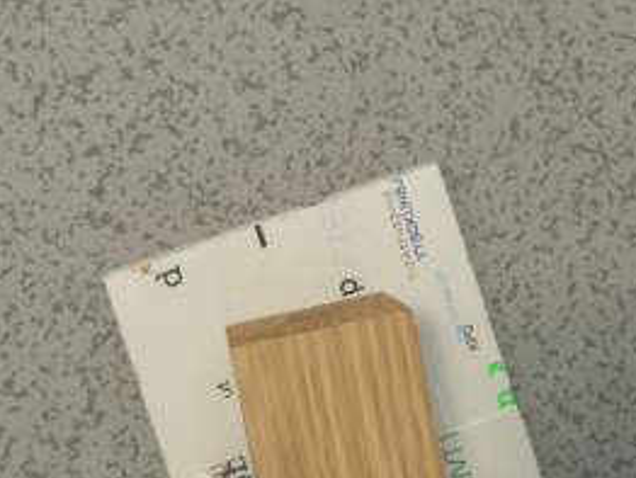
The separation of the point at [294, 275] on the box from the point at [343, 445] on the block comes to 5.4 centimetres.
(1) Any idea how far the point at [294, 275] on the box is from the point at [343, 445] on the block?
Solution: 5.4 centimetres
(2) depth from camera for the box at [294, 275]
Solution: approximately 23.5 centimetres
